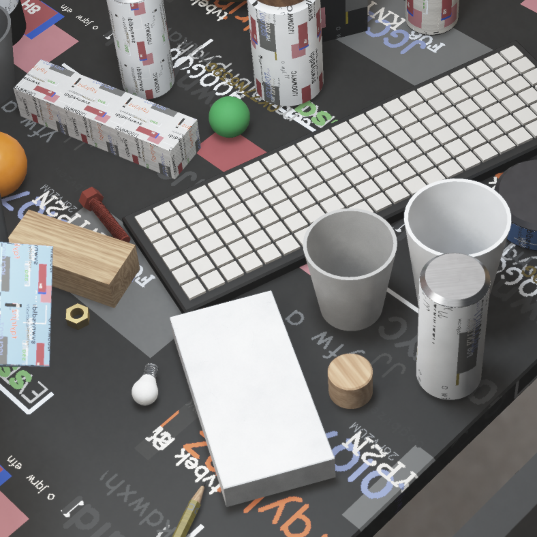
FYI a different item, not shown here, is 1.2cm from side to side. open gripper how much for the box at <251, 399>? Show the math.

Depth: about 117.9 cm
Endpoints: (197, 414), (304, 380)
Size in the image = sqrt((304 - 197)^2 + (414 - 380)^2) = 112 px
Focal length: about 1450 px
Physical size = depth * size in the image / focal length = 117.9 * 112 / 1450 = 9.1 cm
